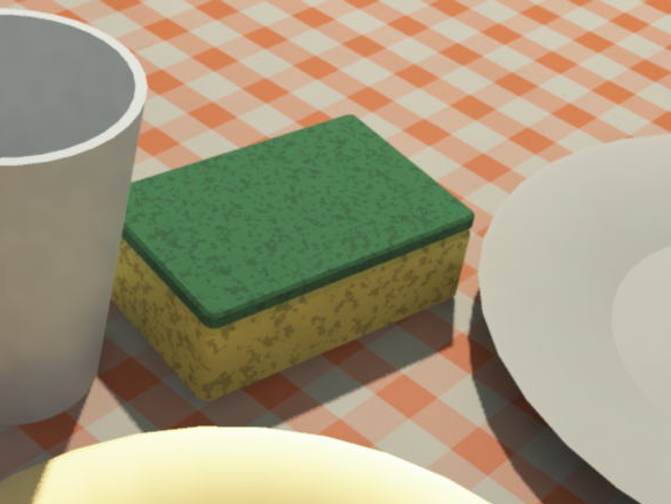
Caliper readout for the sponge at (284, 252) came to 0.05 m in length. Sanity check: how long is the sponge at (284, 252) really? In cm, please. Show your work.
Real span = 5.0 cm (as stated)
Answer: 5.0 cm
